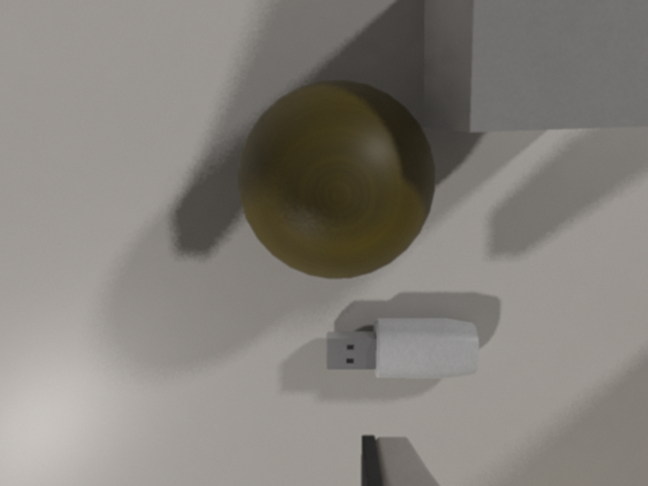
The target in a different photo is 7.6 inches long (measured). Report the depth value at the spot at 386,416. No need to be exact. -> about 6 inches
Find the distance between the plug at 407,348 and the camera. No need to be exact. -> about 5 inches
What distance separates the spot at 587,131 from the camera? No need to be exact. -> about 5 inches
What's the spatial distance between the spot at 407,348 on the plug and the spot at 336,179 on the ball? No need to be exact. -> about 2 inches
